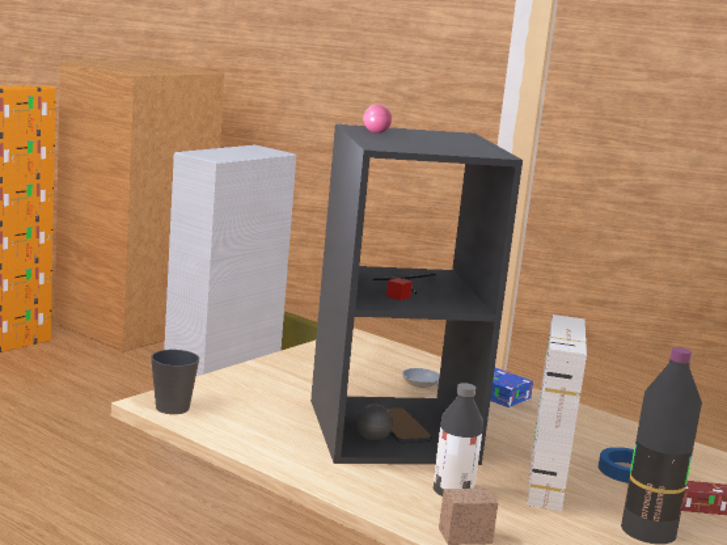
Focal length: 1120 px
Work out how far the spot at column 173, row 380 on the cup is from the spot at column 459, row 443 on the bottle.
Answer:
0.56 meters
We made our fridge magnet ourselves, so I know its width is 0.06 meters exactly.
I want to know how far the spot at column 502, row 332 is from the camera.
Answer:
3.38 meters
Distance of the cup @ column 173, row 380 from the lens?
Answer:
2.06 meters
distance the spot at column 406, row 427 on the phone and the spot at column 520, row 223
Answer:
1.34 meters
